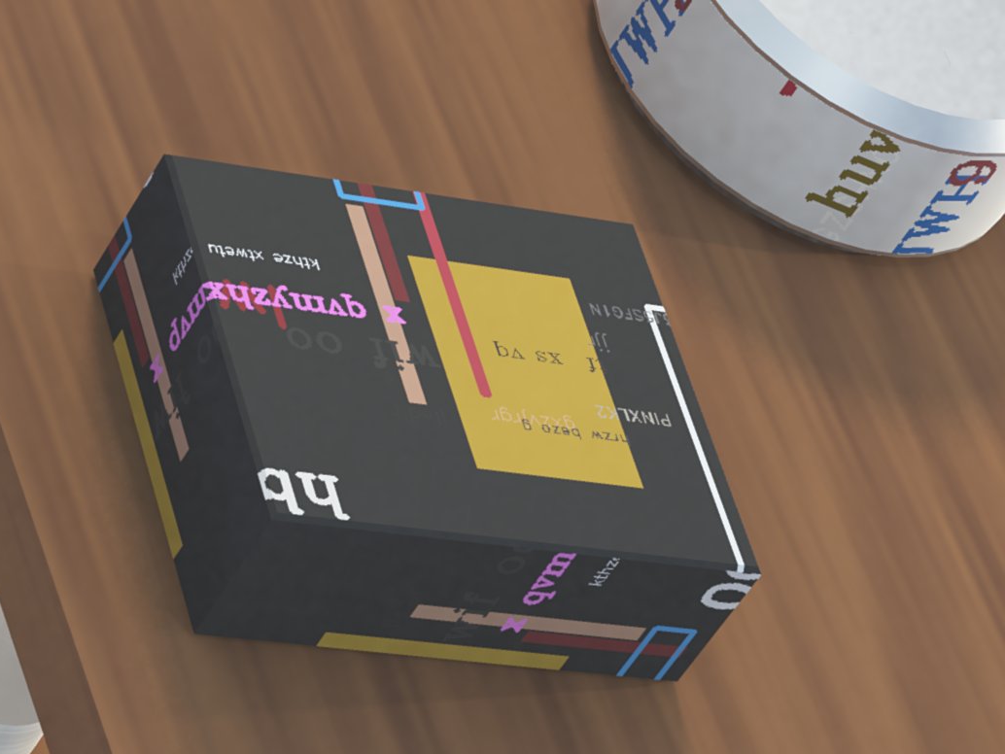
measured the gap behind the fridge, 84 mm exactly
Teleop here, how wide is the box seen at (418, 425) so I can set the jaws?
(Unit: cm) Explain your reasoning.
Distance ≈ 76.8 cm
Edge pixels: (126, 389), (715, 446)
Size in pixels = √((715 - 126)² + (446 - 389)²) = 592 px
Focal length ≈ 5030 px
Actual size = distance × size in pixels / focal length = 76.8 × 592 / 5030 = 9.0 cm
